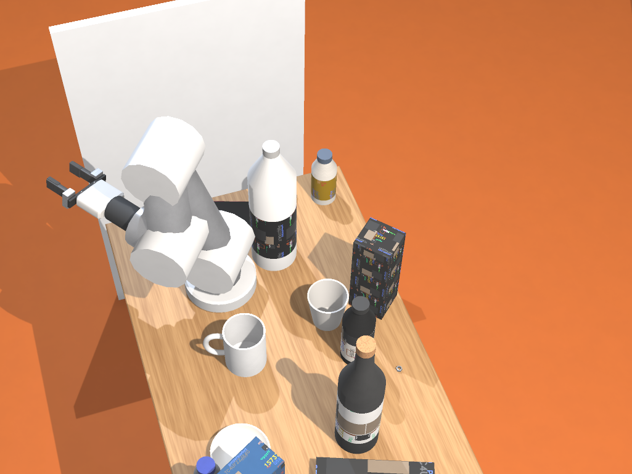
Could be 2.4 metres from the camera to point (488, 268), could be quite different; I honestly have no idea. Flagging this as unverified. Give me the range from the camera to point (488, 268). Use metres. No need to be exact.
Its depth is about 2.8 metres.
